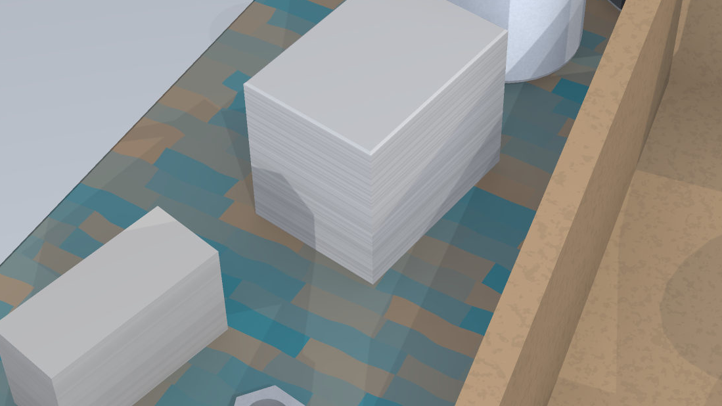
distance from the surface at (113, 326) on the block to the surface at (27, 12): 50.5 in
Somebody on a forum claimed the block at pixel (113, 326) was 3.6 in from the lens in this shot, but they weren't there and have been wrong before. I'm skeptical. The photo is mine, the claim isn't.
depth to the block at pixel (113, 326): 16.5 in
